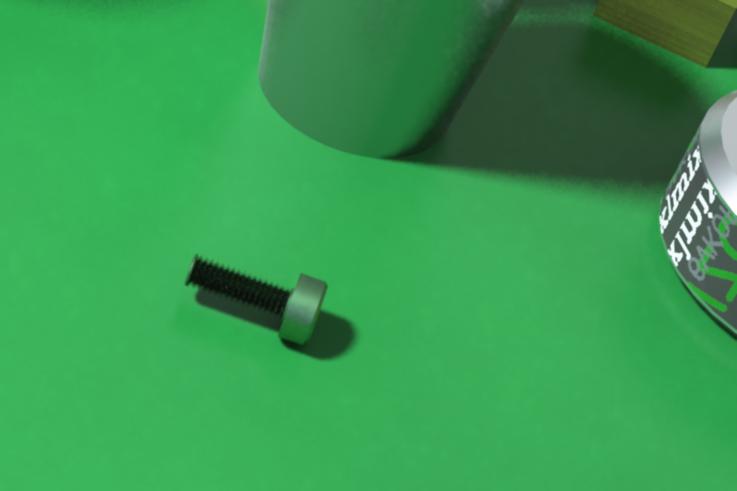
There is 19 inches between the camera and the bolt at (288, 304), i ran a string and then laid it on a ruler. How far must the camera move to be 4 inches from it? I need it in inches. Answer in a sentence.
That would be 15 inches.
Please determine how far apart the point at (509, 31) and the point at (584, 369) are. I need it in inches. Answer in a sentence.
It comes to 6.7 inches.
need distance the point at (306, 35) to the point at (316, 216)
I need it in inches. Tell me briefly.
2.2 inches
